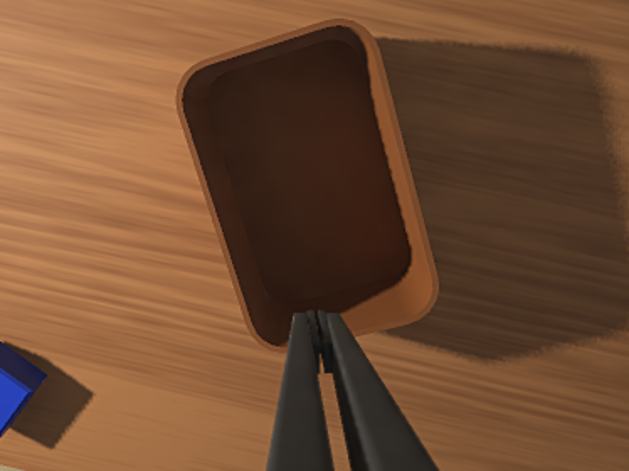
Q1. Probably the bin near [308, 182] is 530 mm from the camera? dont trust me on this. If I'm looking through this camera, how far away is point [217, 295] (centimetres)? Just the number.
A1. 29.4

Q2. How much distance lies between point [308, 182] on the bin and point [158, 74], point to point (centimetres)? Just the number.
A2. 9.1

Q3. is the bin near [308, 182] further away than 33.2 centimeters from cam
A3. nope

